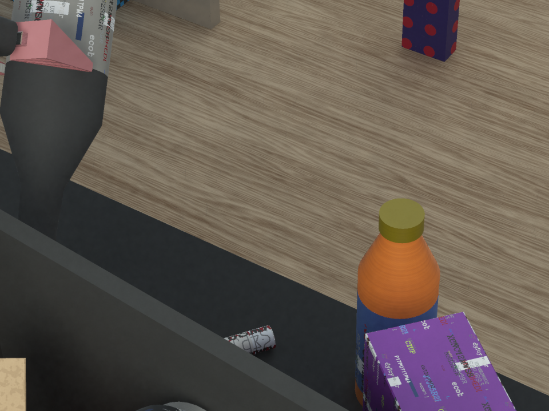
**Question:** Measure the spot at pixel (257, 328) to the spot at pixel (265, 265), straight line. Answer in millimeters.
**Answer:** 1252

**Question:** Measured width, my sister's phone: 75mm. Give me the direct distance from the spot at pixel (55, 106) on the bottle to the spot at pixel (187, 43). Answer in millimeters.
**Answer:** 1802

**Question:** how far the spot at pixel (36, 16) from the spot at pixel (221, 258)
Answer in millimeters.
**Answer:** 260

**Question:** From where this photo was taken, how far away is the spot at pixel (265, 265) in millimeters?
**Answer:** 2340

